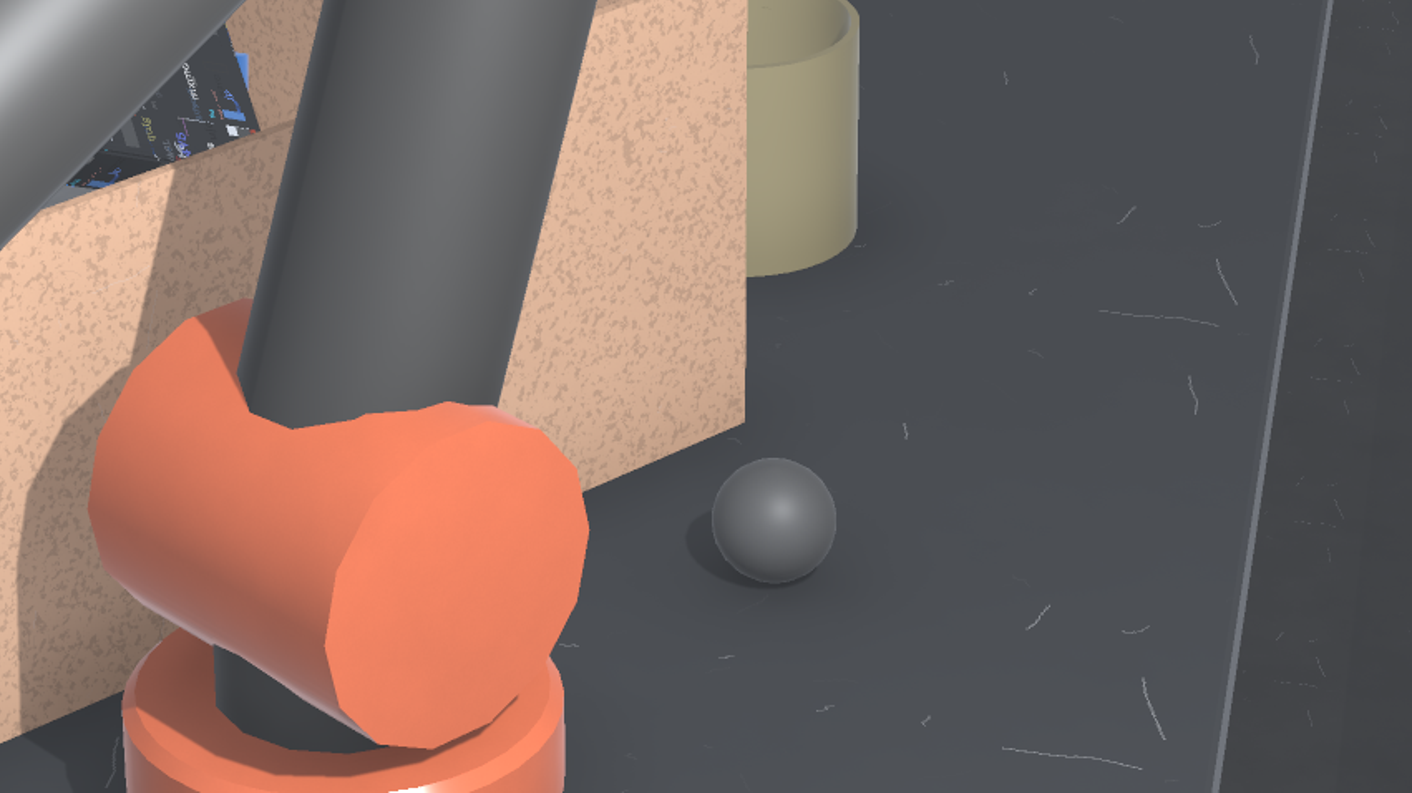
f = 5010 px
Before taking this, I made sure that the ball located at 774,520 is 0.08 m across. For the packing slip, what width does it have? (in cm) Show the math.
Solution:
Real span ≈ 8.0 cm (your figure)
There's nothing to calculate: the width is 8.0 cm.
